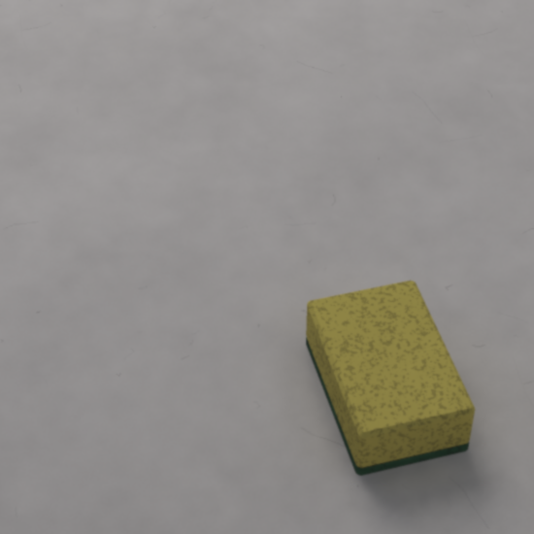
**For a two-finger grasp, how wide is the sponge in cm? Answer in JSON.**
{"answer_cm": 6.6}

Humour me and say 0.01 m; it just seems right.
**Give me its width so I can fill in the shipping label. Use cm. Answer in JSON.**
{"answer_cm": 6.6}

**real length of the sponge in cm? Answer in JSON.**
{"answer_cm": 9.7}

